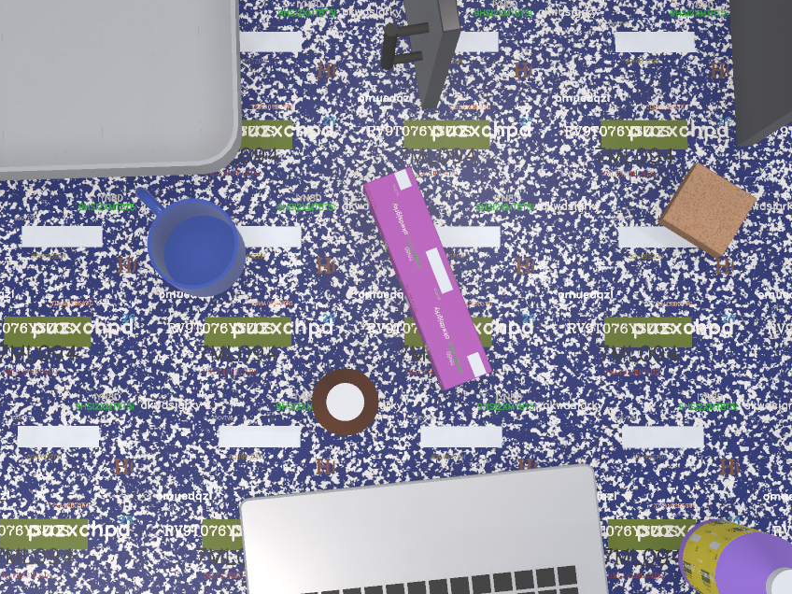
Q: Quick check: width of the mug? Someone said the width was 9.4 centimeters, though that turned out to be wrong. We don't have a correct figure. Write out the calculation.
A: Distance ≈ 108.0 cm
Endpoints: (148, 237), (245, 257)
Size in the image = sqrt((245 - 148)^2 + (257 - 237)^2) = 99 px
Focal length ≈ 1260 px
Physical size = distance * size in the image / focal length = 108.0 * 99 / 1260 = 8.5 cm
